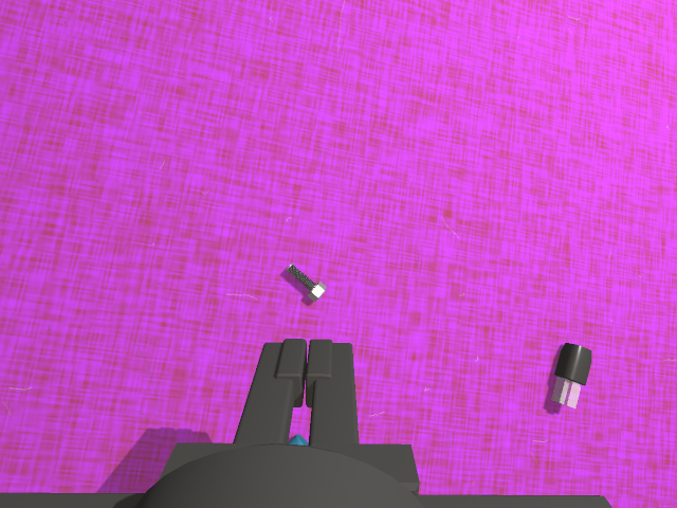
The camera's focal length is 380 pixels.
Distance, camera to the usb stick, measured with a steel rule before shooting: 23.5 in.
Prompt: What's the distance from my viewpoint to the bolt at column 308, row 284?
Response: 8.2 in

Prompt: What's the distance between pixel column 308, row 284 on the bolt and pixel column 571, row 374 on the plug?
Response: 6.5 in

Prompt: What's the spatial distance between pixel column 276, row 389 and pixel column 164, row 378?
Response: 4.9 in

